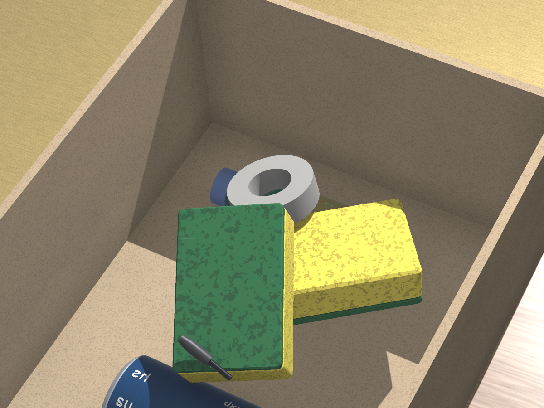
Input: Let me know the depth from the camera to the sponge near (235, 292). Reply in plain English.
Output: 937 mm.
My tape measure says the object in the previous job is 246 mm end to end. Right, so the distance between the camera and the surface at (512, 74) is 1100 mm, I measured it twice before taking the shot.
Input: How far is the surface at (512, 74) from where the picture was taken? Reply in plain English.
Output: The answer is 1100 mm.
